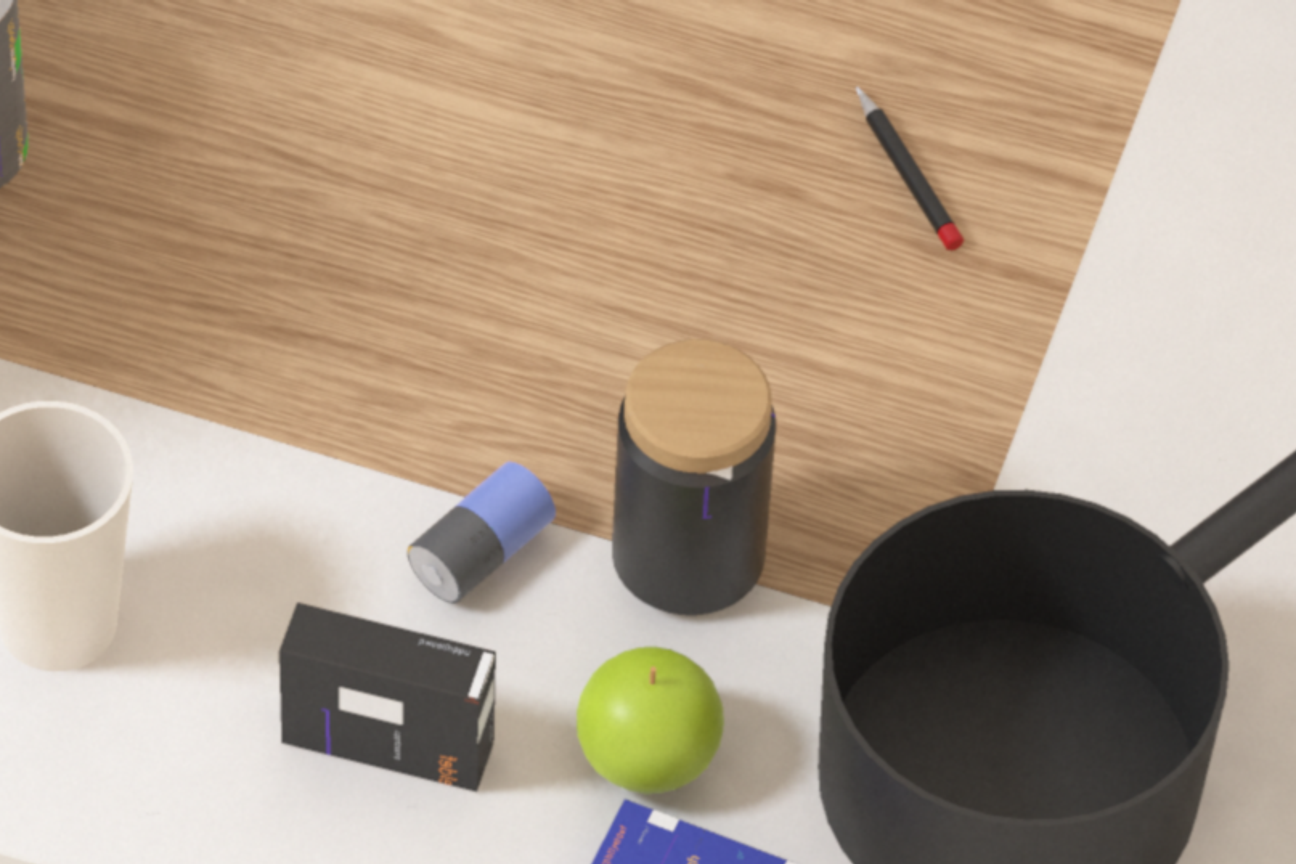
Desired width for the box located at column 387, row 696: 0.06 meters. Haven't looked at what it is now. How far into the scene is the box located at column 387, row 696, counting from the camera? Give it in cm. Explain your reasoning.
Actual size ≈ 9.3 cm
Edge pixels: (279, 670), (493, 723)
Size in pixels = √((493 - 279)² + (723 - 670)²) = 220 px
Focal length ≈ 6350 px
Distance from the camera = focal length × actual size / size in pixels = 6350 × 9.3 / 220 = 268.4 cm
